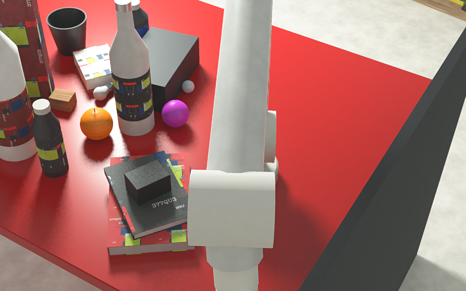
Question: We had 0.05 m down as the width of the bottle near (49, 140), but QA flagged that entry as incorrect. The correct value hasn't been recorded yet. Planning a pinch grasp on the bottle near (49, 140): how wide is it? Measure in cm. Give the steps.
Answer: Distance from the camera ≈ 131.3 cm
Edges: (35, 141), (62, 135)
Span in pixels = sqrt((62 - 35)^2 + (141 - 135)^2) = 28 px
Focal length ≈ 710 px
True span = distance from the camera * span in pixels / focal length = 131.3 * 28 / 710 = 5.2 cm
